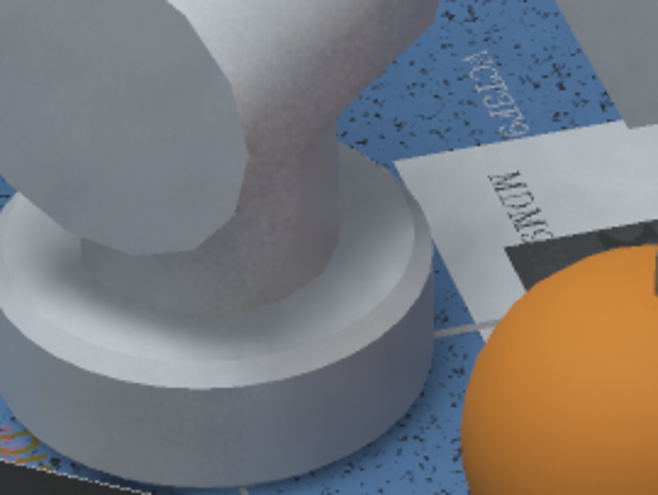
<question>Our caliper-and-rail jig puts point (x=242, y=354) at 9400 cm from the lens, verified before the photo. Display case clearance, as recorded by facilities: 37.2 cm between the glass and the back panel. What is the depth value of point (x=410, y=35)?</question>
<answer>106.3 cm</answer>
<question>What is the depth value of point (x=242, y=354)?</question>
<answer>That 9400 cm doesn't fit this picture. I'd estimate 105.2 cm.</answer>
